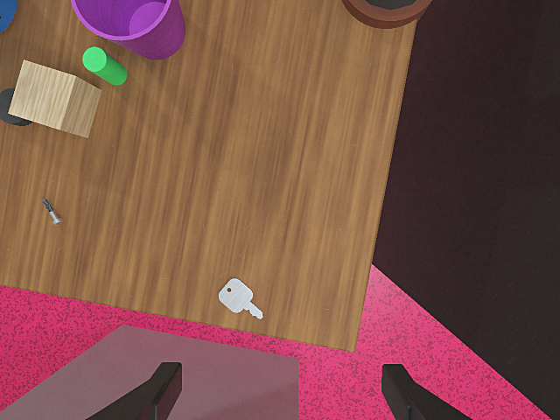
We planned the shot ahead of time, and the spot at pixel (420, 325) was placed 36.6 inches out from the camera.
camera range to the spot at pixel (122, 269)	11.6 inches.
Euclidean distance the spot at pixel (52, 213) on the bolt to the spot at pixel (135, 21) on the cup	5.6 inches.
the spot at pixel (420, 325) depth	36.6 inches.
